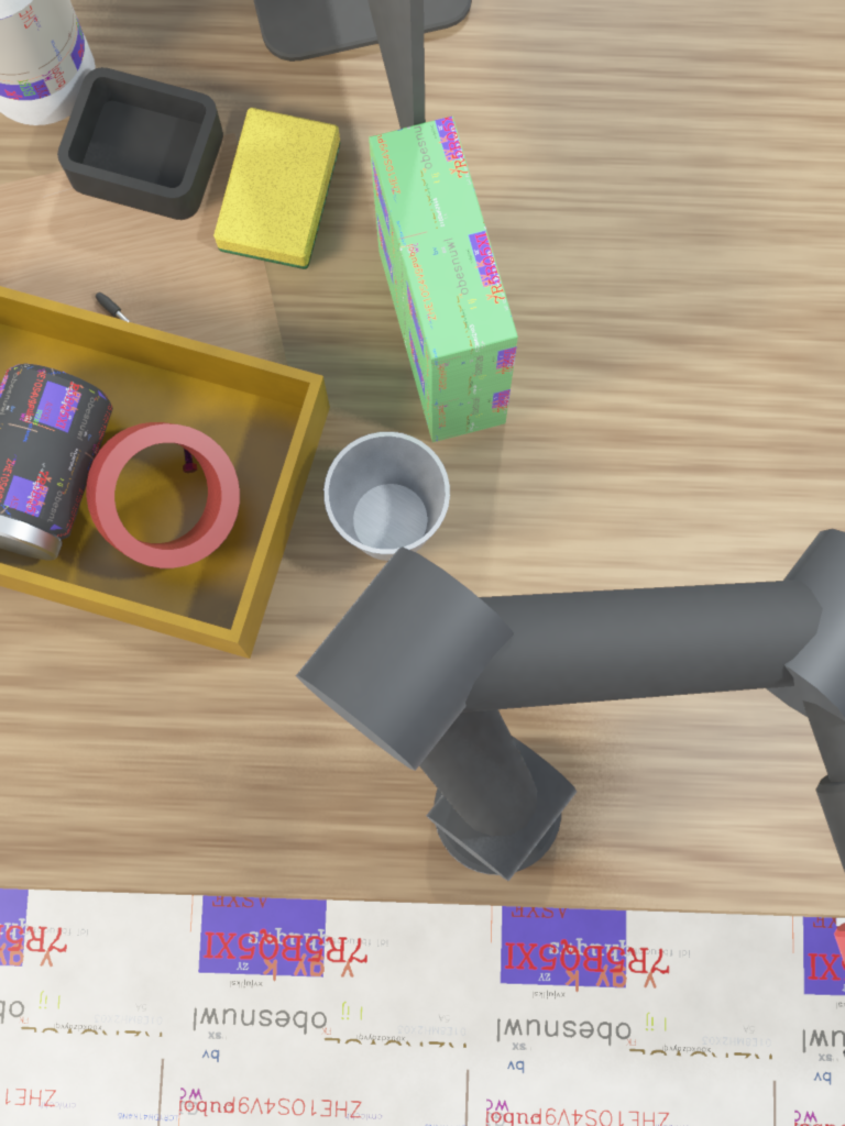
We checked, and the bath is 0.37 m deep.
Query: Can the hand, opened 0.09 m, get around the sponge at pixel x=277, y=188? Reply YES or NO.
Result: YES
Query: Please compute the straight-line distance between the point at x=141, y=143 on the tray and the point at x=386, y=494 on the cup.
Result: 0.34 m
